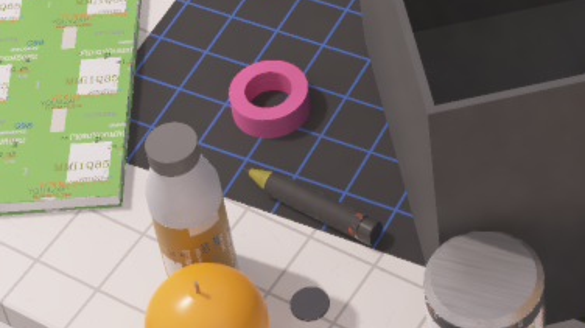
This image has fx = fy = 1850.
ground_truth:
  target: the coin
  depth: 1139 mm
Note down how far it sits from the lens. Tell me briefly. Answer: It's 1139 mm away.
